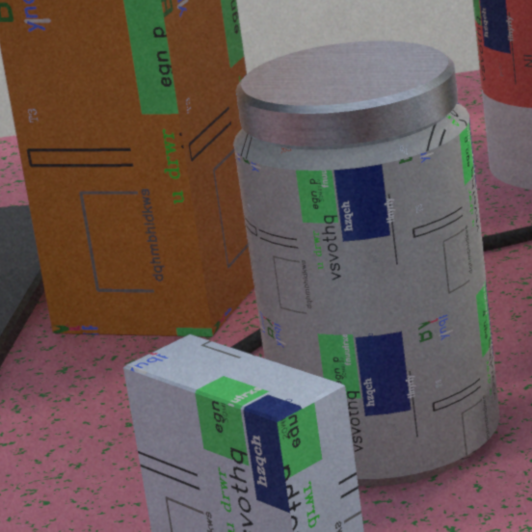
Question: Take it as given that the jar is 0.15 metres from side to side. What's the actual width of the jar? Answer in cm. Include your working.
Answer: True size ≈ 15.0 cm (given)
So the width is 15.0 cm.
